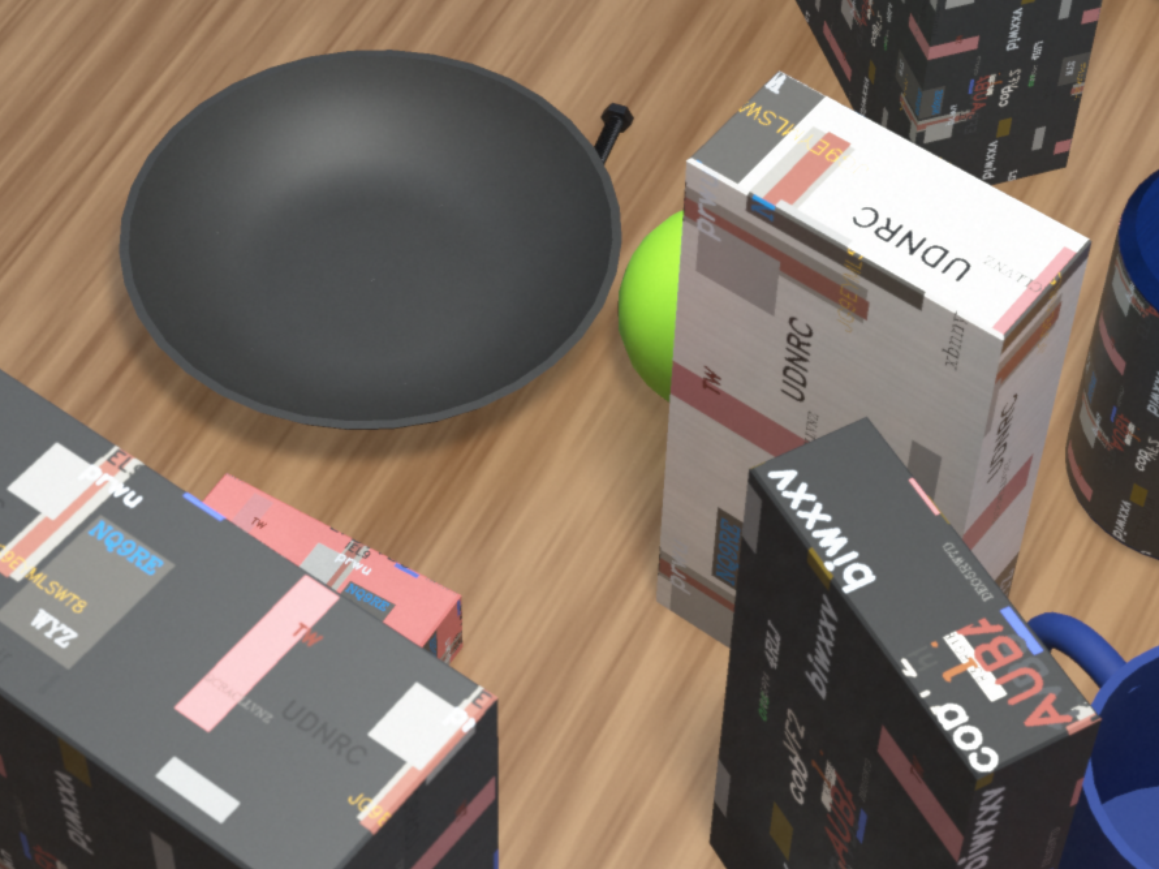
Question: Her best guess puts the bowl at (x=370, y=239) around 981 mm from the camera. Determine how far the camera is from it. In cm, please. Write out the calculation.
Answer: True size ≈ 15.7 cm
Edges: (120, 239), (621, 239)
Size in the image = 621 − 120 = 501 px
Focal length ≈ 2980 px
Distance = focal length × true size ÷ size in the image = 2980 × 15.7 ÷ 501 = 93.4 cm
